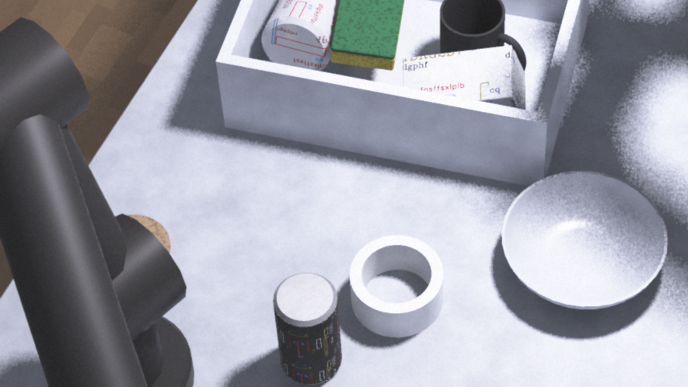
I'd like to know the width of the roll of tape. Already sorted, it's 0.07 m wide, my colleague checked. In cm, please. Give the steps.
Real size = 7.0 cm (as stated)
So the width is 7.0 cm.
